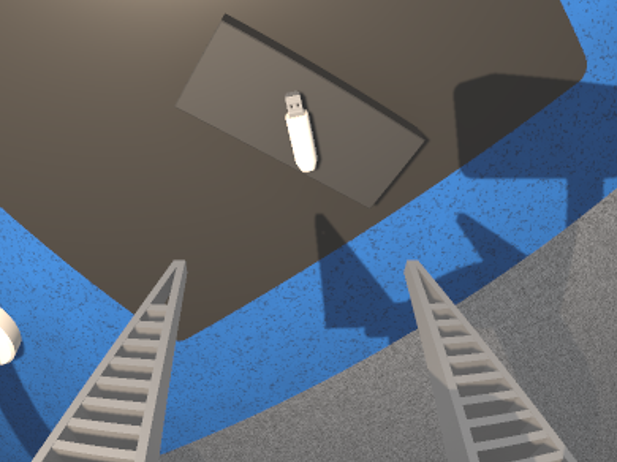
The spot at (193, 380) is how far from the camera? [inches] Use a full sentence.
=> The camera sees the spot at (193, 380) at a depth of 17.4 inches.
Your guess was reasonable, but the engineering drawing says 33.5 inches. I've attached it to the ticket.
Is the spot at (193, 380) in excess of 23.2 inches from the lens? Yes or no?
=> Yes.
